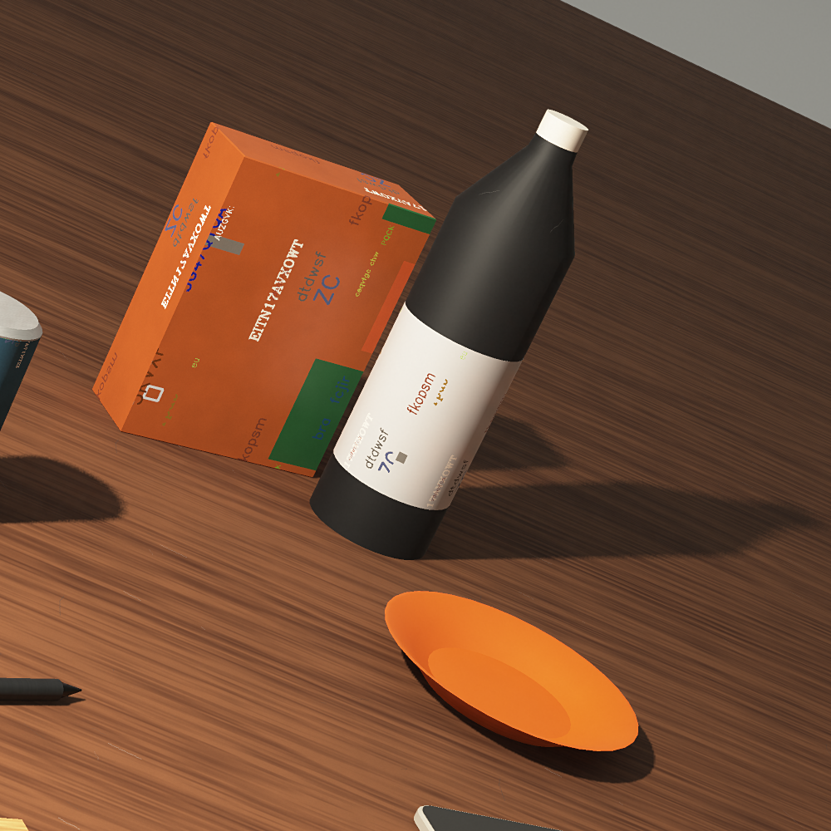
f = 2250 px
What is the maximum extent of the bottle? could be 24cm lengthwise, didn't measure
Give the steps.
Distance from the camera ≈ 147.8 cm
Edge pixels: (356, 544), (569, 117)
Size in pixels = √((569 - 356)² + (544 - 117)²) = 477 px
Real size = distance from the camera × size in pixels / focal length = 147.8 × 477 / 2250 = 31.3 cm
